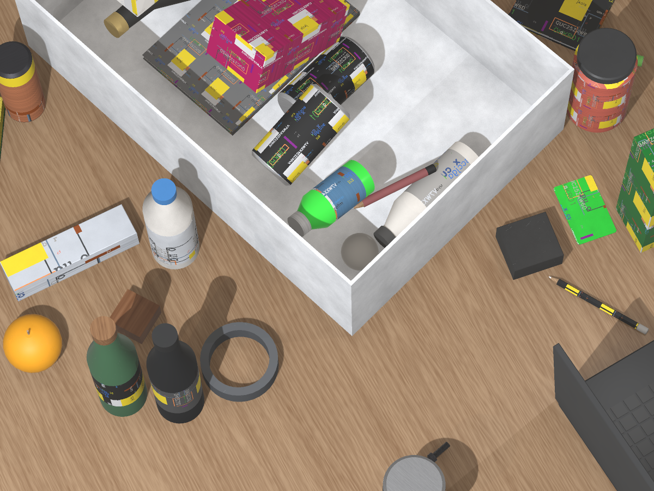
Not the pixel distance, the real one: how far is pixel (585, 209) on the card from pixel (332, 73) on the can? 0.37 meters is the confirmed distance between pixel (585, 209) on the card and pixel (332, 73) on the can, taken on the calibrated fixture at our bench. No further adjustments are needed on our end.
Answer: 0.37 meters
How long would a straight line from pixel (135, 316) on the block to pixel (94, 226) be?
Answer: about 0.13 meters
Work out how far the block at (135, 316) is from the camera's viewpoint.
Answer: about 2.78 meters
